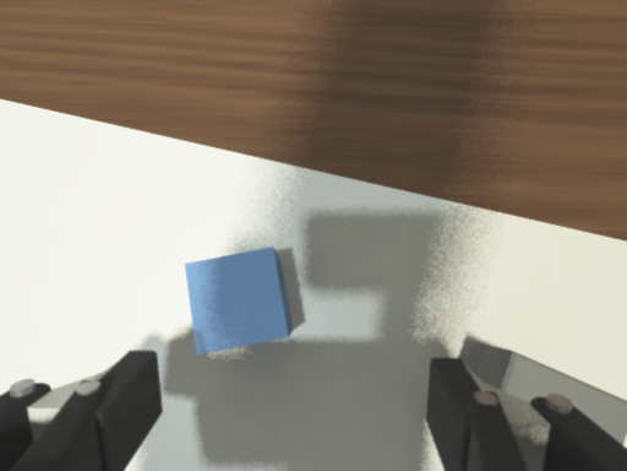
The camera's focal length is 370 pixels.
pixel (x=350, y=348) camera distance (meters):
0.16
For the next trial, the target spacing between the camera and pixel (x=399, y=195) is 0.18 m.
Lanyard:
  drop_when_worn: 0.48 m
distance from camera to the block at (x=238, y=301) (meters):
0.13
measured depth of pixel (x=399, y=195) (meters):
0.17
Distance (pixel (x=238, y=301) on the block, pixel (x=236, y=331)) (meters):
0.01
